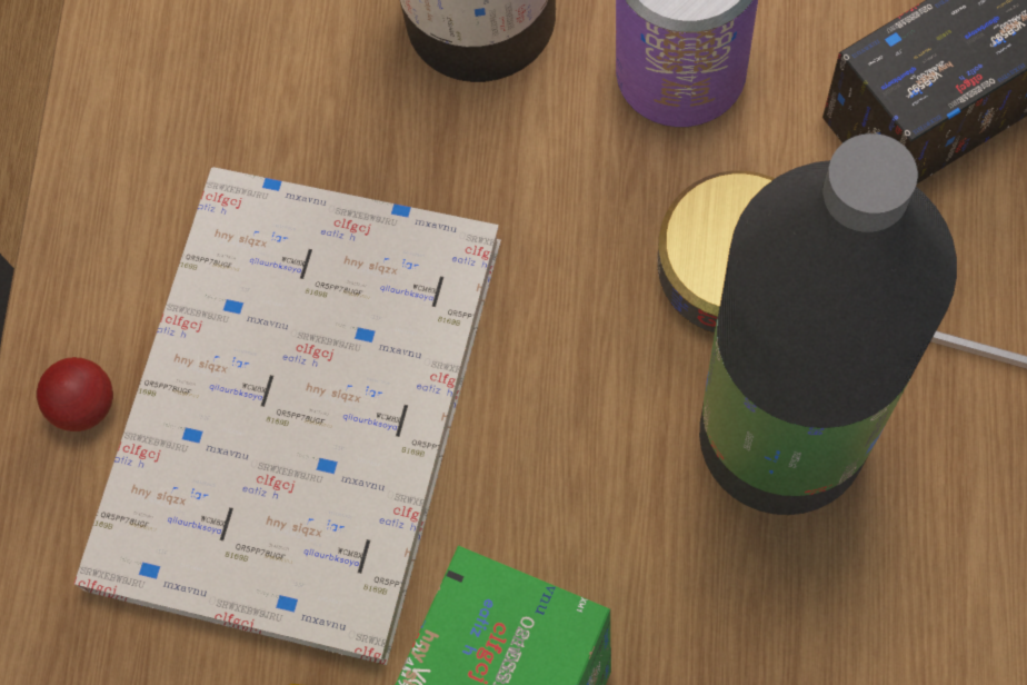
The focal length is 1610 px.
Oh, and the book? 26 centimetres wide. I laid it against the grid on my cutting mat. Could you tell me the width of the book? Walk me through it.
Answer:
True size = 26.0 cm (given)
There's nothing to calculate: the width is 26.0 cm.
